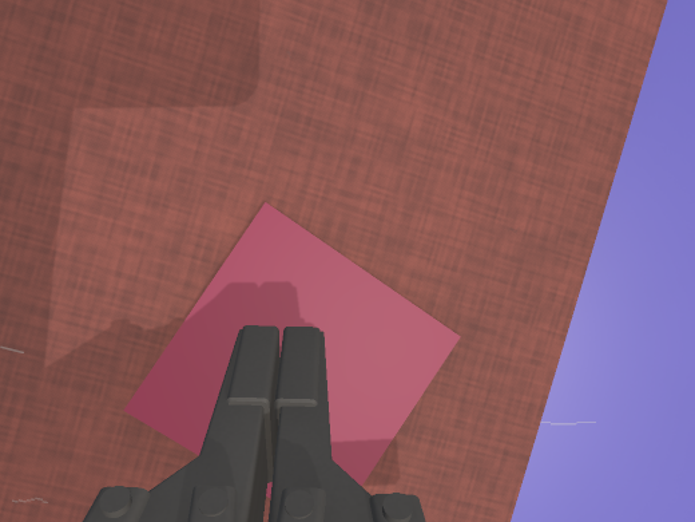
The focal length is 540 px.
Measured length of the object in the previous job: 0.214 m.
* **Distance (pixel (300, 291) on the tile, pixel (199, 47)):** 0.07 m
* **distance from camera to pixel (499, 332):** 0.16 m
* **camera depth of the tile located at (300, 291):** 0.147 m
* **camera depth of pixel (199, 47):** 0.143 m
